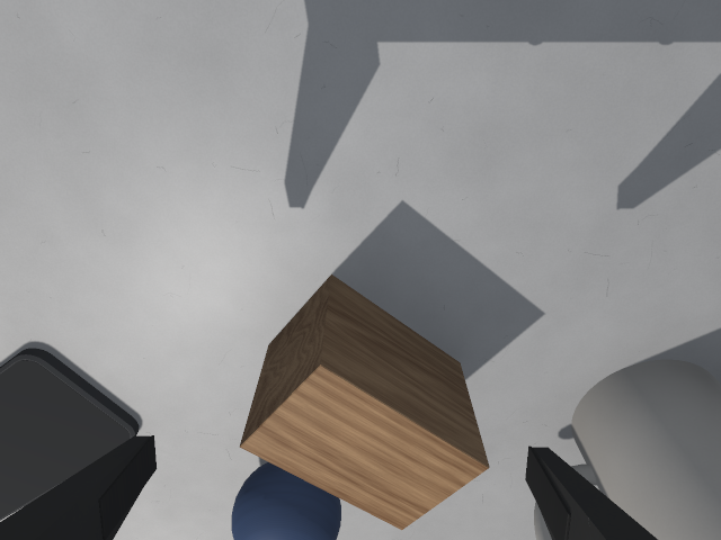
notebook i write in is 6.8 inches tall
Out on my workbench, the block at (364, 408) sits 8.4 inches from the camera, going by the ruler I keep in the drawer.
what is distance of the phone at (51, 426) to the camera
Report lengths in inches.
12.5 inches
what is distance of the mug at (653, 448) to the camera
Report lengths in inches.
10.2 inches
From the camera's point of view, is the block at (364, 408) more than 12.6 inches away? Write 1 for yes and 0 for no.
0
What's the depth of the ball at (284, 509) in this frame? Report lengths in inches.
11.4 inches
